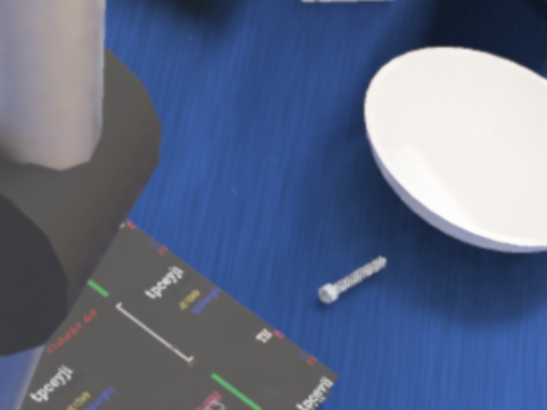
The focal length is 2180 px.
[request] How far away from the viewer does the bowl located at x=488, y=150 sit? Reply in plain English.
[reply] Roughly 0.889m.
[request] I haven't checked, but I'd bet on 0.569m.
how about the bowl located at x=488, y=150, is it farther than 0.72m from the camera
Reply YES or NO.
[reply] YES
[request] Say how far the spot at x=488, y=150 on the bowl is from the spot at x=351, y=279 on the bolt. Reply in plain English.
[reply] roughly 0.108m
